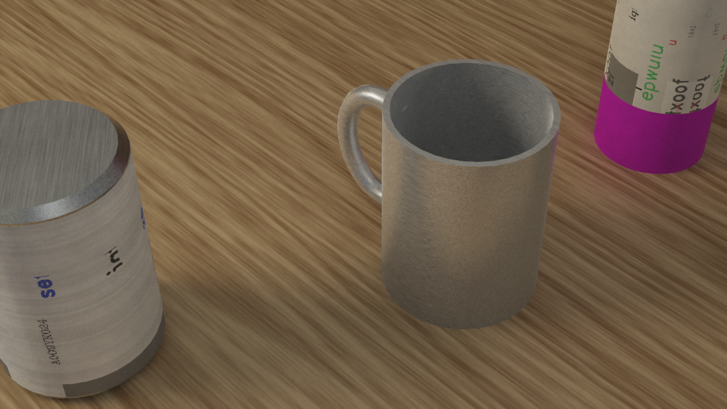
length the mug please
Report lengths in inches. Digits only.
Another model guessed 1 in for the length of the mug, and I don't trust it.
4.8
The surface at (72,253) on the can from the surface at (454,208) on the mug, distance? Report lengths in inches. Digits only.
6
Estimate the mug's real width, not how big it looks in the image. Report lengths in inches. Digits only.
3.2
